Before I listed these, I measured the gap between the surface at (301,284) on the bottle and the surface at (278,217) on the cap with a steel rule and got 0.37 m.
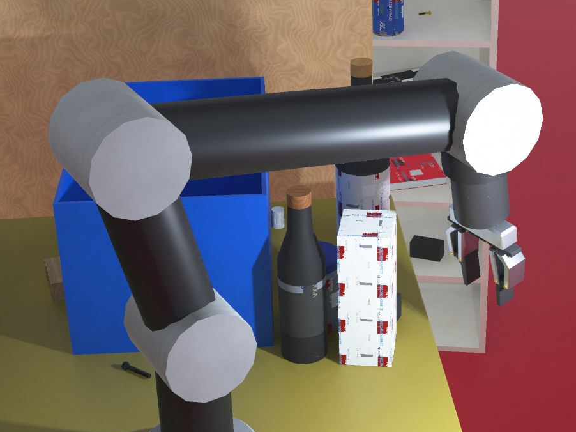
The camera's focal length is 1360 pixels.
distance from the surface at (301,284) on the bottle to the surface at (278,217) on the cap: 0.37 m
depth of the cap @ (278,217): 2.01 m
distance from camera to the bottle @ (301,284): 1.65 m
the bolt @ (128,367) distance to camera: 1.7 m
